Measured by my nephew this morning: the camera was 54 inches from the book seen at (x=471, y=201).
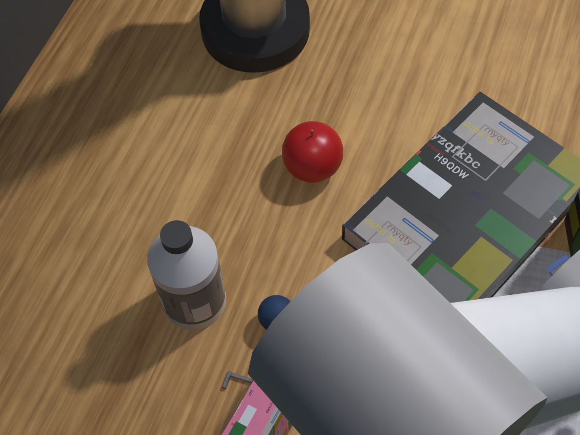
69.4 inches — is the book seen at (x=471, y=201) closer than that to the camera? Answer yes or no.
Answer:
Yes.
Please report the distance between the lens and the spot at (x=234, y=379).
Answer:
The depth is 50.9 inches.
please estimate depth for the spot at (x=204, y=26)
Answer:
It's 61.2 inches away.
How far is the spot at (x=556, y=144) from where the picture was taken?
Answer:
55.8 inches from the camera.
